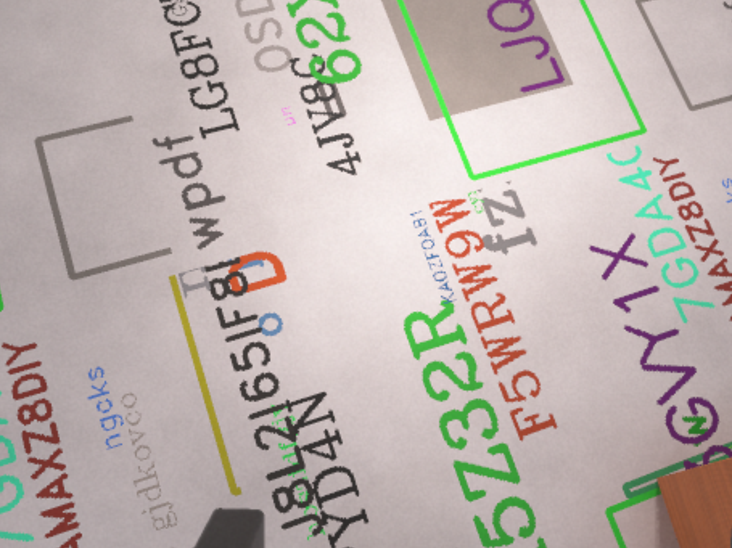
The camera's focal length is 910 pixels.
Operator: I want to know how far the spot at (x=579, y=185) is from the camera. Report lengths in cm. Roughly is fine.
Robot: approximately 27 cm
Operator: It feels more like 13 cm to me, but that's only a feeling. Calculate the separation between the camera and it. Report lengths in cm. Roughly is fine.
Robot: approximately 27 cm
